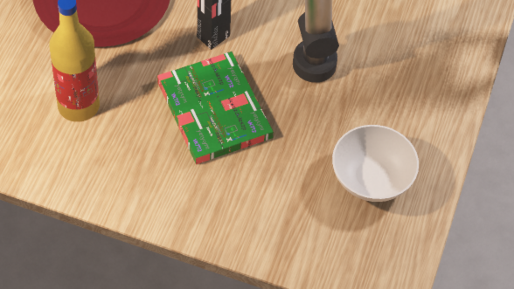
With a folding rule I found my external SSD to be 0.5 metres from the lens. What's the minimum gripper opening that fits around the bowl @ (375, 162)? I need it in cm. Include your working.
Distance: about 245.2 cm
Edges: (333, 163), (418, 163)
Size in the image = 418 - 333 = 85 px
Focal length: about 1420 px
Physical size = distance * size in the image / focal length = 245.2 * 85 / 1420 = 14.7 cm
